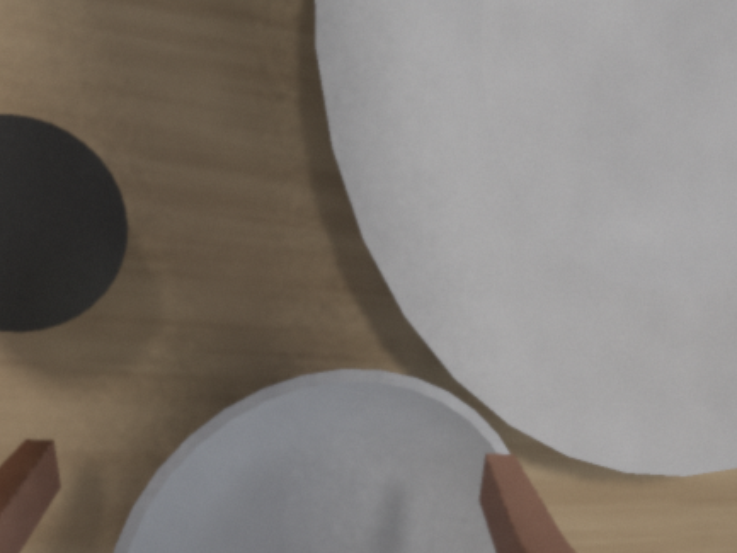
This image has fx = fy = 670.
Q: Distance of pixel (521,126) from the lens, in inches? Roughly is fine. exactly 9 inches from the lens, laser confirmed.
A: 9 inches
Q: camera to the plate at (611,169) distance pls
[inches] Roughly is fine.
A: Approximately 10 inches
